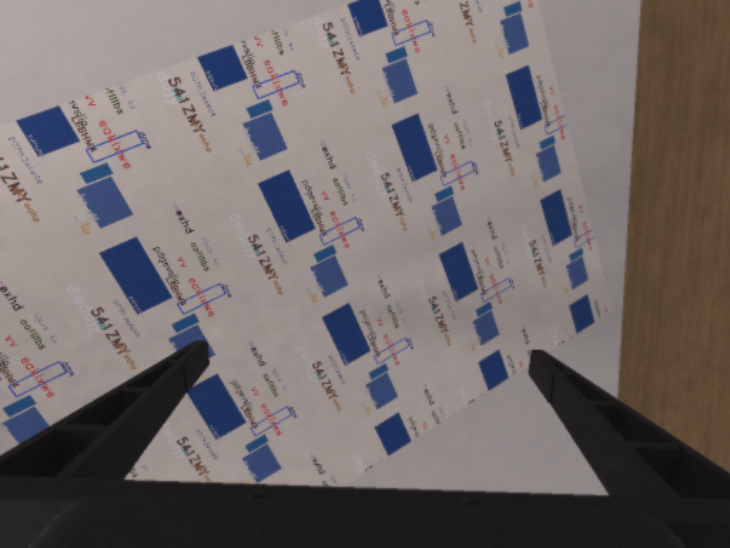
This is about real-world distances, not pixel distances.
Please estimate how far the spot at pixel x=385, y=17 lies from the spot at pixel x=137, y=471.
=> ~22.9 cm
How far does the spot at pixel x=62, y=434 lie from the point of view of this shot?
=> ~9.5 cm
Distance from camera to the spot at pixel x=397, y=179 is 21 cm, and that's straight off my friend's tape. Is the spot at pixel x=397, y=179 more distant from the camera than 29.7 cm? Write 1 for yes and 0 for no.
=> 0
